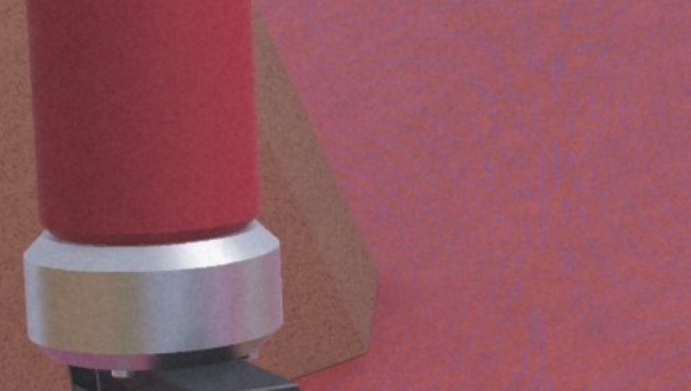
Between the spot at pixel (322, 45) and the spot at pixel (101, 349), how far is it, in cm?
386.8 cm

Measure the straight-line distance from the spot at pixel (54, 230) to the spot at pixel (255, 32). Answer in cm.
269.8 cm

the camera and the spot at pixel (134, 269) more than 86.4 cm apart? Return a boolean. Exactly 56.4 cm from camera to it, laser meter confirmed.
false

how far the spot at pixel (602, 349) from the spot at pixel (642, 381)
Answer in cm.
11.6 cm

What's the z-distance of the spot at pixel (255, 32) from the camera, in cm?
326.7 cm

